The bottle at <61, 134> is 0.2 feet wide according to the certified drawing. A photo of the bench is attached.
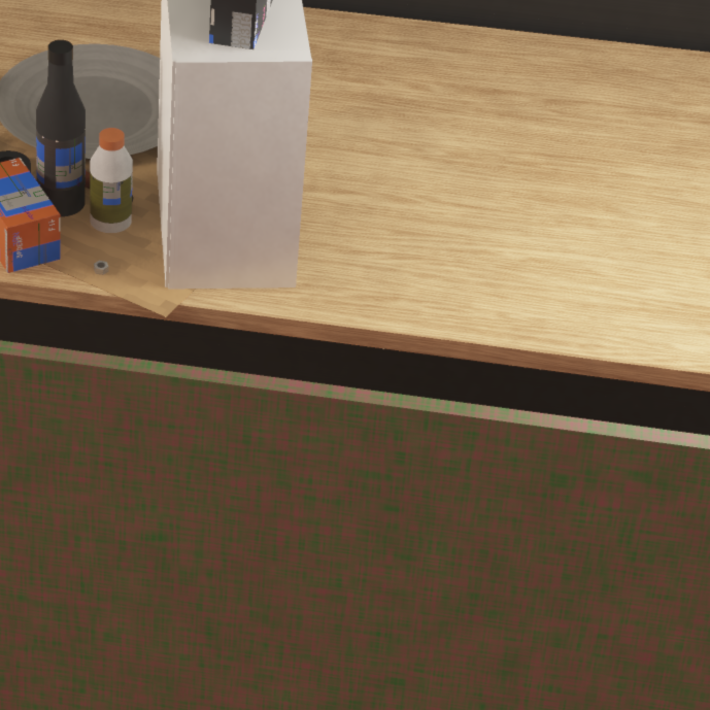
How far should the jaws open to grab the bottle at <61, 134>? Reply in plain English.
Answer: According to the information above, 0.2 feet.
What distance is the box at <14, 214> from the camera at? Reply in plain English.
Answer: It's 10 feet away.
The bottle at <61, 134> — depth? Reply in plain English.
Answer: 10.1 feet.
